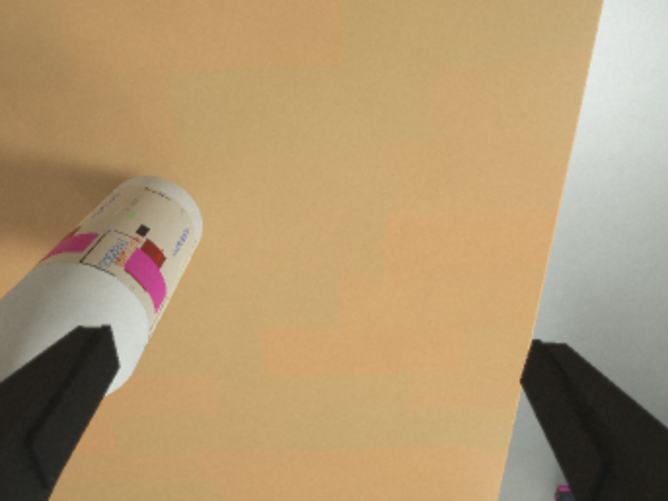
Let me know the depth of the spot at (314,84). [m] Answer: 0.233 metres
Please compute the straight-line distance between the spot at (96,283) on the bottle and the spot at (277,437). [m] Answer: 0.229 metres
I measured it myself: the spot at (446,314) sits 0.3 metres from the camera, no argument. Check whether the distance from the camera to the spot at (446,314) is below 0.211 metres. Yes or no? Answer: no
